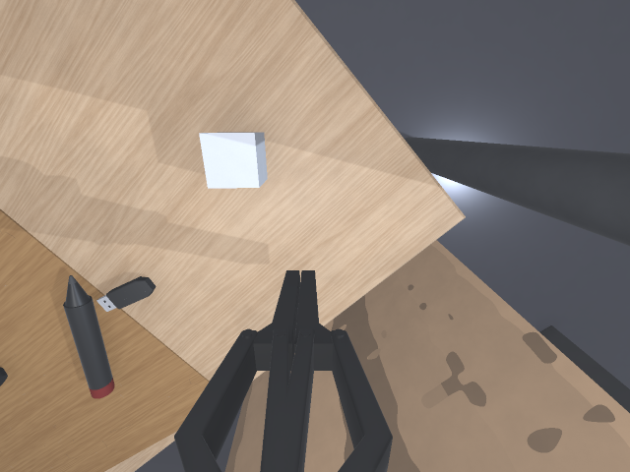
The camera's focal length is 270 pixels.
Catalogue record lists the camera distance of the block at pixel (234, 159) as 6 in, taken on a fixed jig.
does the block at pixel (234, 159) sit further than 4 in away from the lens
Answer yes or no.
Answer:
Yes.
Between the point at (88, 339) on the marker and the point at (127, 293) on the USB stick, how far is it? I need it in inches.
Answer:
2
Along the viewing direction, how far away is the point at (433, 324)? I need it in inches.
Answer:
23
